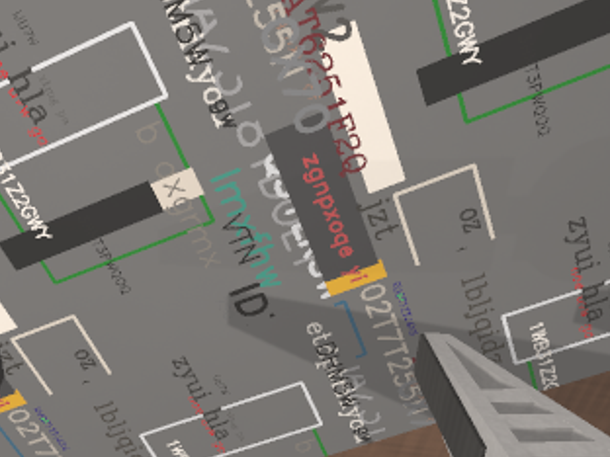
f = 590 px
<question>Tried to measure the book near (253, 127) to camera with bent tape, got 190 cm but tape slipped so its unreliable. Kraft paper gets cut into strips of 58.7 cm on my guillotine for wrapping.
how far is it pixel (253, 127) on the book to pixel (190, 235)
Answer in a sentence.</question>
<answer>In the real scene, pixel (253, 127) on the book and pixel (190, 235) are separated by 3 cm, point to point.</answer>
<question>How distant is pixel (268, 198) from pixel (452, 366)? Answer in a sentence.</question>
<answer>Between pixel (452, 366) and pixel (268, 198), the distance is 5.5 cm.</answer>
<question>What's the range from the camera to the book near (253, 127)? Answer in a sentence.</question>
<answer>The distance from the camera to the book near (253, 127) is 12.9 cm.</answer>
